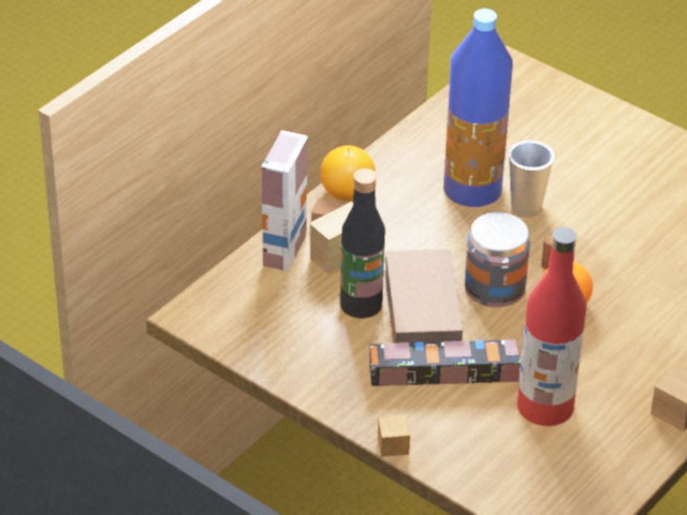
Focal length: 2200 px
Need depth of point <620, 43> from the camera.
about 15.3 ft

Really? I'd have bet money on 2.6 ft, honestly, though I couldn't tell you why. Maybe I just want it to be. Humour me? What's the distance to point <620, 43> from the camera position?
about 15.3 ft

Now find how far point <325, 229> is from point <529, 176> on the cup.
about 1 ft

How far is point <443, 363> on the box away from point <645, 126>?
about 2.1 ft

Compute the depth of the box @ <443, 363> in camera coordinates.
about 9.6 ft

